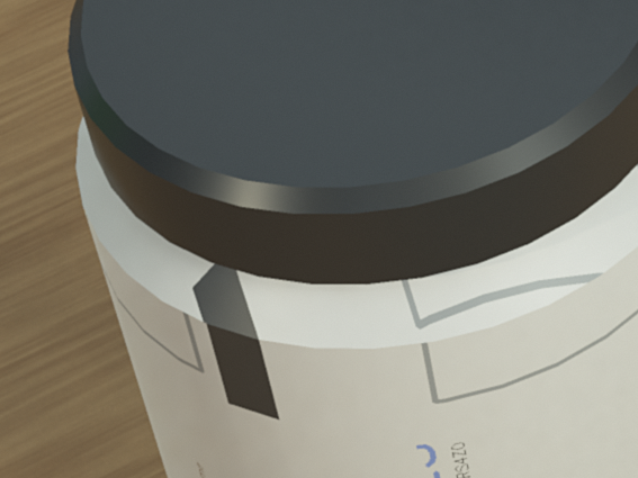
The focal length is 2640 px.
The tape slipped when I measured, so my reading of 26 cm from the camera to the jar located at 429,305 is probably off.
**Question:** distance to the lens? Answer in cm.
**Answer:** about 29.1 cm

